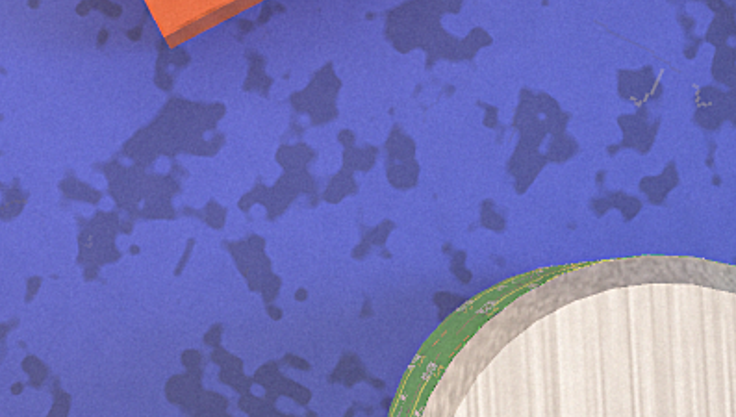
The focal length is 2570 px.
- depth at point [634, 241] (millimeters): 474
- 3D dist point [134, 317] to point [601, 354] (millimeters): 132
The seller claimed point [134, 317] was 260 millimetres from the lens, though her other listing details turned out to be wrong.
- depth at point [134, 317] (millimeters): 471
